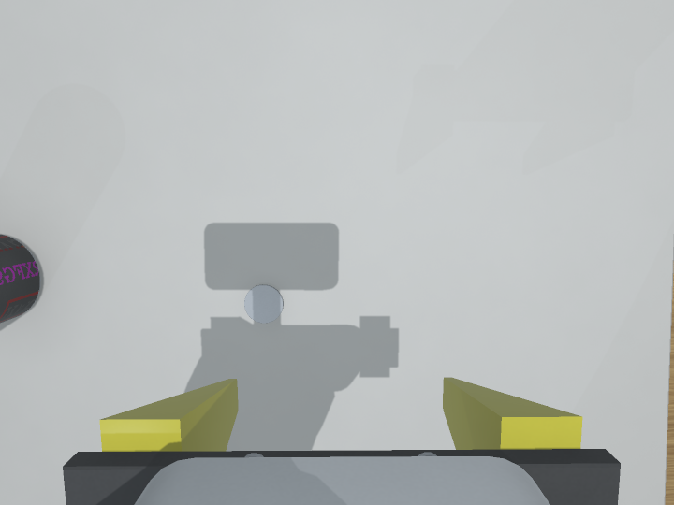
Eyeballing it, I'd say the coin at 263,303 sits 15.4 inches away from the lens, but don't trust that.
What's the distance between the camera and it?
10.5 inches

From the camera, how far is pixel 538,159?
9.9 inches

